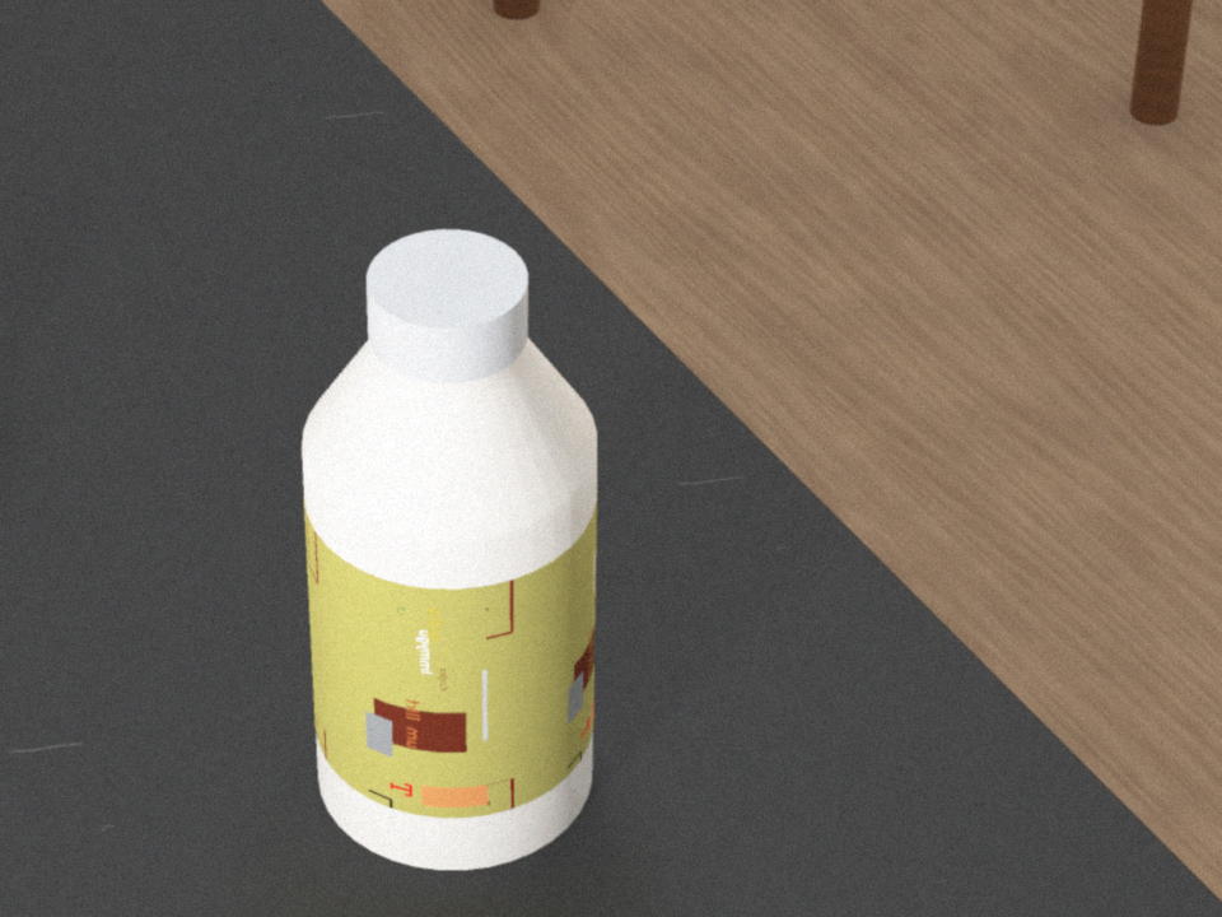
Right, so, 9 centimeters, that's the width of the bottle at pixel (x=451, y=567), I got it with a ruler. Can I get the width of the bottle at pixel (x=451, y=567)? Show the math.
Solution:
True size = 9.0 cm (from the question)
Answer: 9.0 cm
